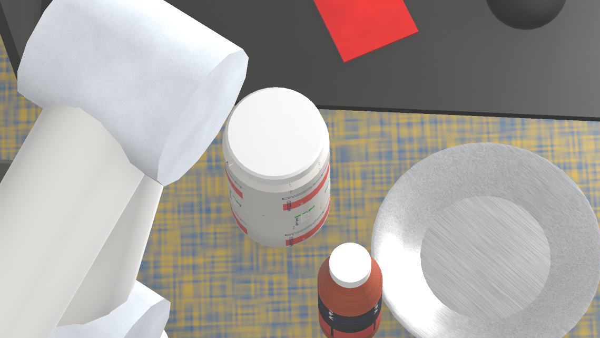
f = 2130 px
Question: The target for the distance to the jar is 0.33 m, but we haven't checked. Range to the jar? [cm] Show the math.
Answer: Actual span ≈ 7.6 cm
Edge pixels: (226, 172), (329, 162)
Span in the image = √((329 - 226)² + (172 - 162)²) = 103 px
Depth = focal length × actual span / span in the image = 2130 × 7.6 / 103 = 157.2 cm
